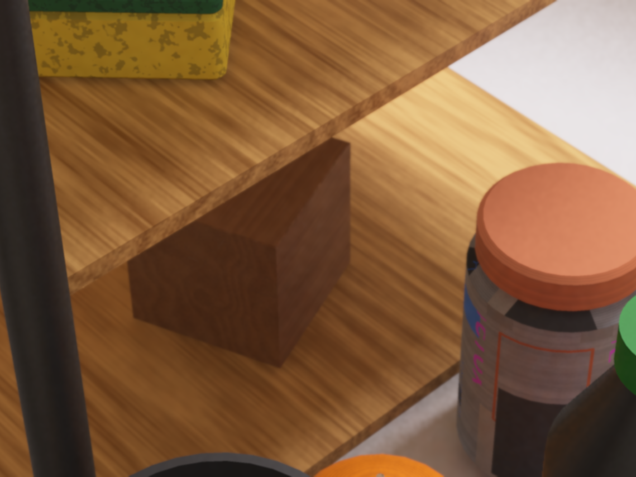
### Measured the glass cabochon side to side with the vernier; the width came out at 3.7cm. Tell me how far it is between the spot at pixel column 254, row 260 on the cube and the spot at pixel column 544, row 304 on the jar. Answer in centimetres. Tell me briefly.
11.3cm or so.

